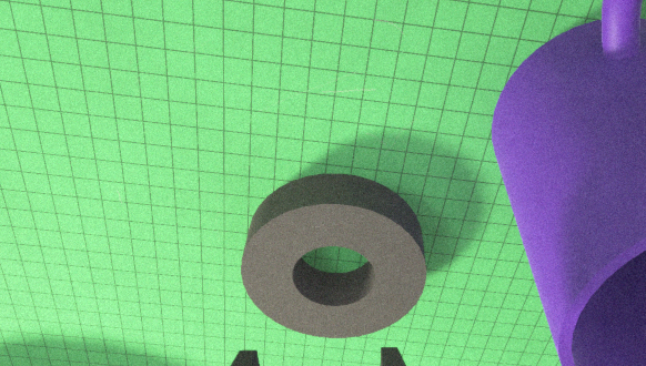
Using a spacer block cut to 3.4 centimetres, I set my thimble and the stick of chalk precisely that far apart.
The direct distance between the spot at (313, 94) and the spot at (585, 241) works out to 10.8 centimetres.
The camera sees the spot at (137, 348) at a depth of 29.3 centimetres.
